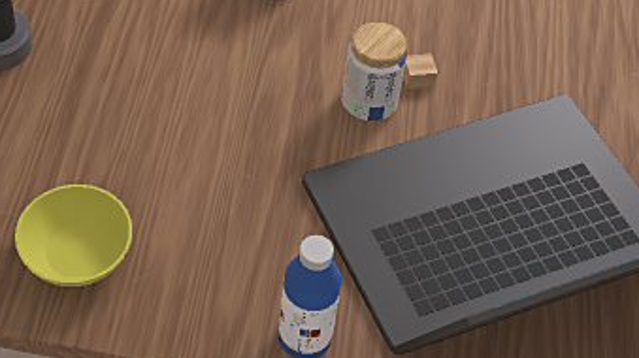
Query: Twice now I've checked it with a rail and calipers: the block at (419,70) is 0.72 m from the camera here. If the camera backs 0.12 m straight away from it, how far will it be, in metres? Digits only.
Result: 0.84
